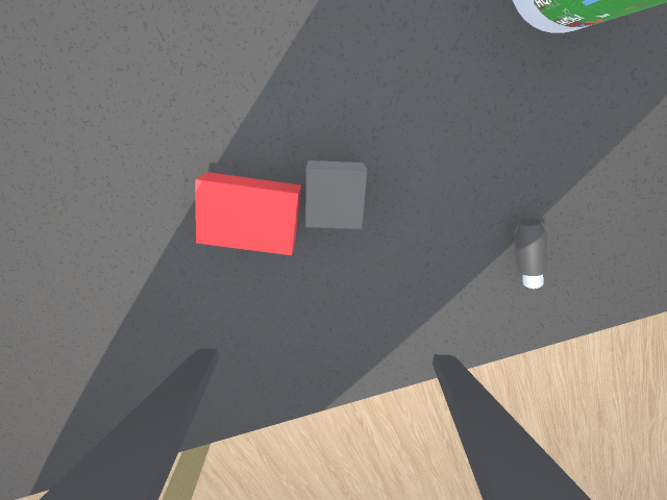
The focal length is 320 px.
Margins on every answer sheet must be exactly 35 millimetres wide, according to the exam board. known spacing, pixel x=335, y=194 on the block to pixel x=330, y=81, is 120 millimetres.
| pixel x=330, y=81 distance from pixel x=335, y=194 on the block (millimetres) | 120 |
